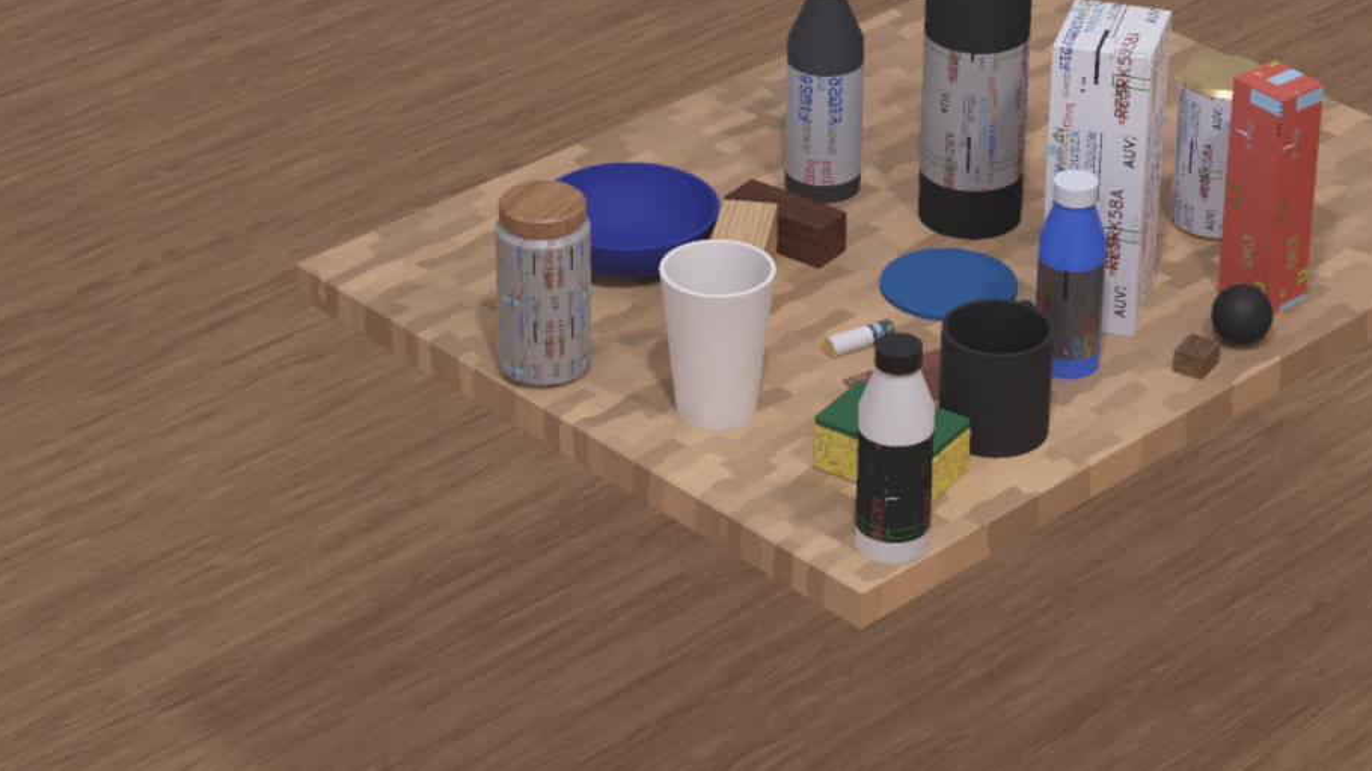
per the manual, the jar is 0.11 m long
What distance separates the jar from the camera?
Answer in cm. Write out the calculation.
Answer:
Real span = 11.0 cm (given)
Endpoints: (542, 180), (542, 387)
Span in the image = 387 - 180 = 207 px
Focal length ~ 3890 px
Depth = focal length * real span / span in the image = 3890 * 11.0 / 207 = 206.7 cm
